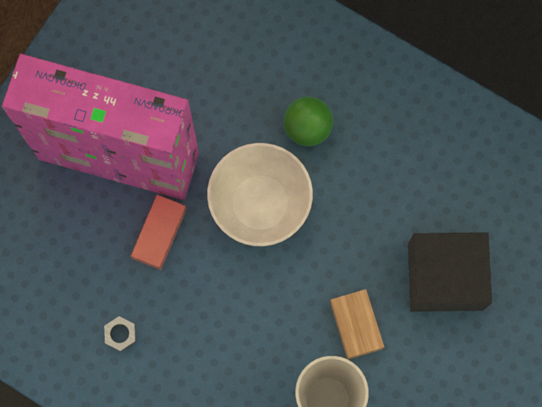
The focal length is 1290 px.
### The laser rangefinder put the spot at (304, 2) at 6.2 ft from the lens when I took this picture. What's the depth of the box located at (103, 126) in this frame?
5.2 ft

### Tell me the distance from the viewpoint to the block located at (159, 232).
5.9 ft

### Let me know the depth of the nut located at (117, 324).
5.8 ft

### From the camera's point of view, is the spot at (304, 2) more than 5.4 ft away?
yes

